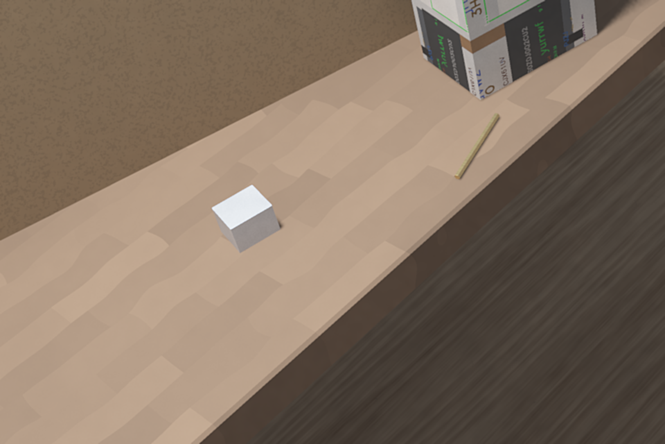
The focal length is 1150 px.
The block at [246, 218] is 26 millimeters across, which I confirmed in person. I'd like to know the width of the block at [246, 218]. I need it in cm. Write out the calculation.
Actual span = 2.6 cm (your figure)
Answer: 2.6 cm
